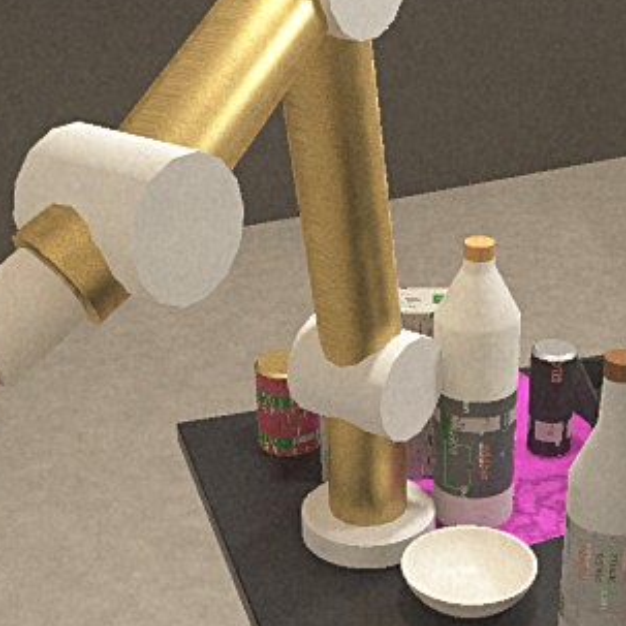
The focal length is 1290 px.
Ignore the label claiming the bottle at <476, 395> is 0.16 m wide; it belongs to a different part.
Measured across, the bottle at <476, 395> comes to 0.08 m.
